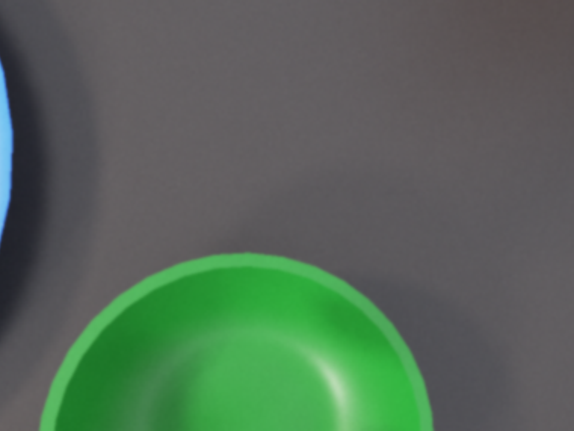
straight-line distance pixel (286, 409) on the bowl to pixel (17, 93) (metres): 0.112
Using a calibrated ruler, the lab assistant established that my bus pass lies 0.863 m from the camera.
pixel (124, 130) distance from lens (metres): 0.175
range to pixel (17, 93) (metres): 0.174
